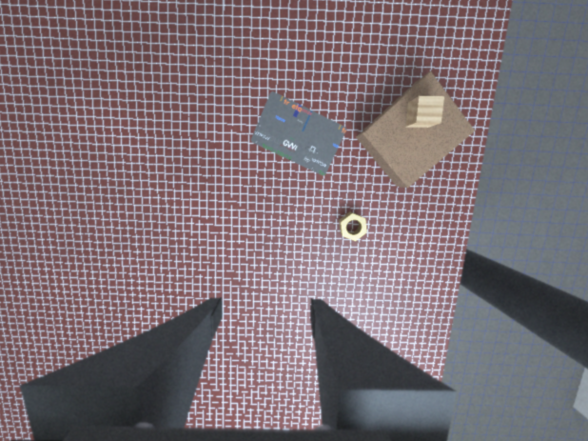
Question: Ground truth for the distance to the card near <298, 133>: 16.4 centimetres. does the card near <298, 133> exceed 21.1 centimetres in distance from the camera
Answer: no

